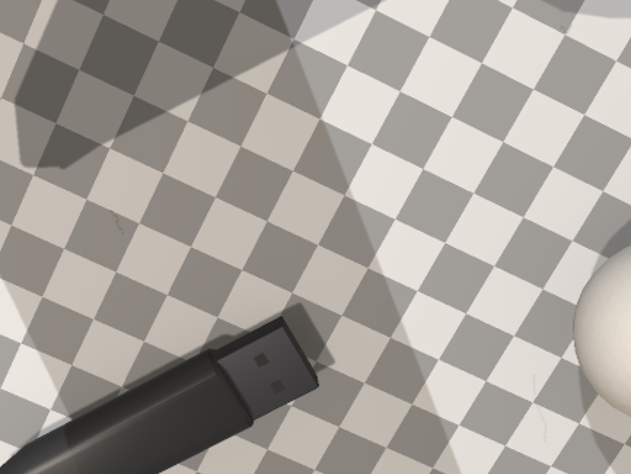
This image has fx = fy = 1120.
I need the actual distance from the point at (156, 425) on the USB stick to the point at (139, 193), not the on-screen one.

Estimated: 3.6 cm.

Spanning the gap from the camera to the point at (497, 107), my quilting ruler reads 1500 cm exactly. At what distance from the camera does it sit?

I think there's been a mix-up: it looks like 17.1 cm, not 1500 cm.

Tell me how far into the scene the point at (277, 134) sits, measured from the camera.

Looks like 16.9 cm.

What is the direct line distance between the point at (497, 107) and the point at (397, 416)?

I get 5.2 cm.

